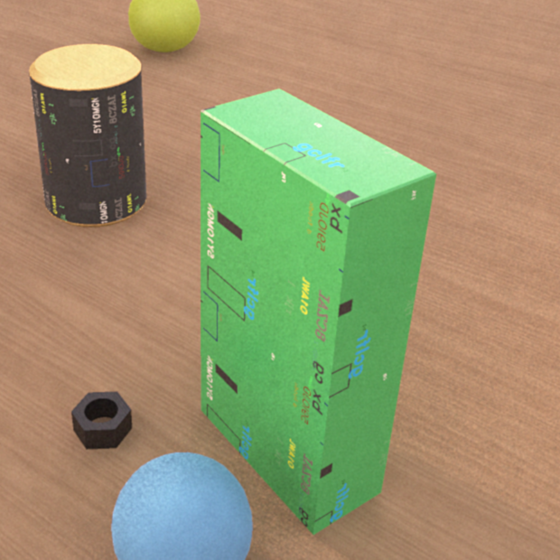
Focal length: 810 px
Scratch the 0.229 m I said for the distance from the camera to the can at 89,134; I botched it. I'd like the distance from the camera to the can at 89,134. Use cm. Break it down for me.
Actual size ~ 12.6 cm
Endpoints: (82, 44), (102, 226)
Apparent size = sqrt((102 - 82)**2 + (226 - 44)**2) = 183 px
Distance from the camera = focal length * actual size / apparent size = 810 * 12.6 / 183 = 55.8 cm
